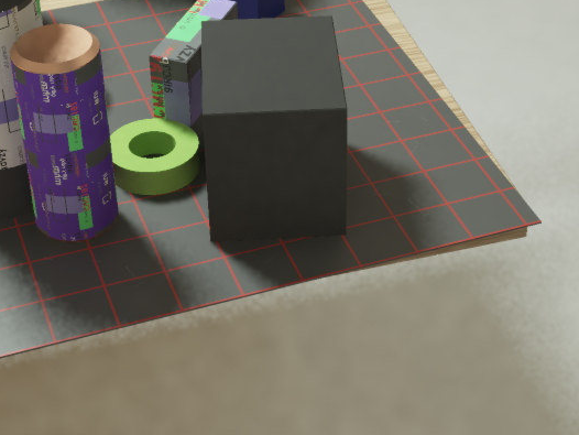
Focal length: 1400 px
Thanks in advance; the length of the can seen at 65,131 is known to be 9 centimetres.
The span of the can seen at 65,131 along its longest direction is 9 centimetres.
